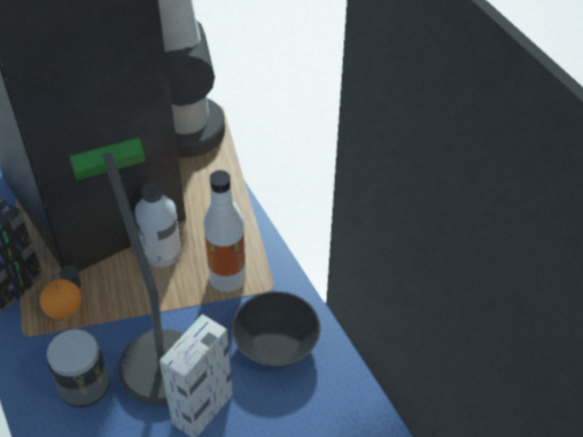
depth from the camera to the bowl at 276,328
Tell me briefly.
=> About 1.315 metres.
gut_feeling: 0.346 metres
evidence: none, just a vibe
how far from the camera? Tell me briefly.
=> 1.315 metres, roughly.
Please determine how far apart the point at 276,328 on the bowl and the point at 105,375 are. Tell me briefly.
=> 0.266 metres
